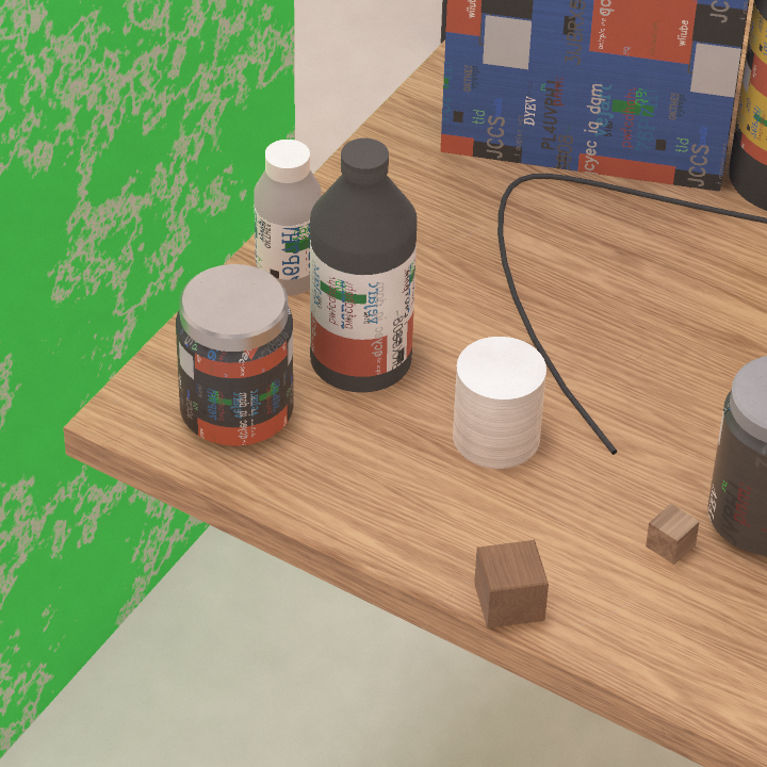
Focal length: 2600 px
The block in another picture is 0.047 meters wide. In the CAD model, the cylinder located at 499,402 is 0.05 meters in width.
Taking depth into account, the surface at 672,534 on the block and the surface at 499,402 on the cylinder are 0.12 meters apart.
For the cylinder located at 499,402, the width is 0.05 meters.
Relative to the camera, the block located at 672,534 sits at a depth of 1.45 meters.
